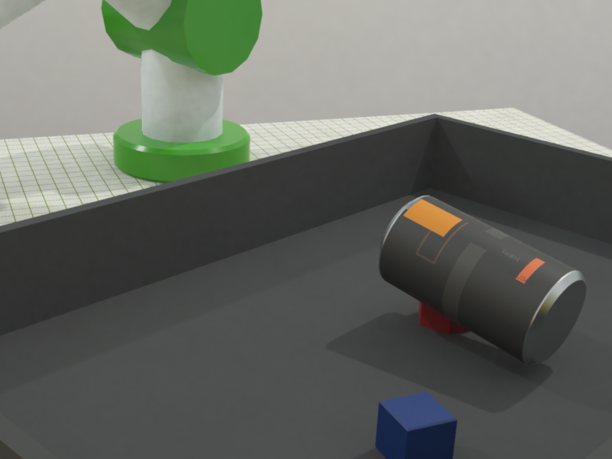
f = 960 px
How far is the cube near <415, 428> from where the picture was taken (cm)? 49.7 cm
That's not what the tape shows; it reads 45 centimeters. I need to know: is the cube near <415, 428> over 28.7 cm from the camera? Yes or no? yes
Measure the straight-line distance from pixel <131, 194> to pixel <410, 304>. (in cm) 19.7 cm
